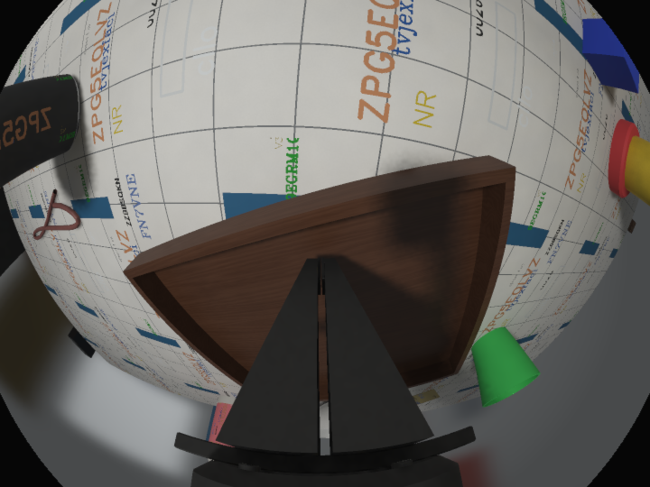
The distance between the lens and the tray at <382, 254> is 13.1 centimeters.
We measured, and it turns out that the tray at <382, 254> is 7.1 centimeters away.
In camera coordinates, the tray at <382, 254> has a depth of 7.1 centimeters.
